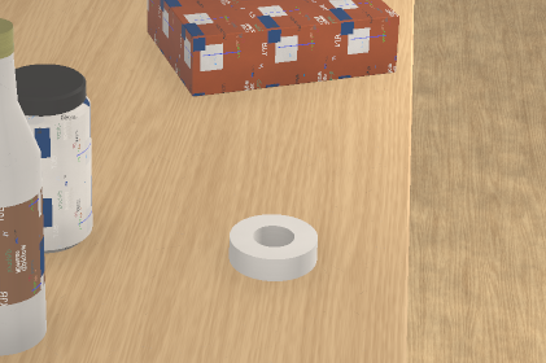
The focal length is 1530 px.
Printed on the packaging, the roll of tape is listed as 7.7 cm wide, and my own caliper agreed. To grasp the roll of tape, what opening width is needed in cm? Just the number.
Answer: 7.7
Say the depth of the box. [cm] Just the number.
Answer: 169.5
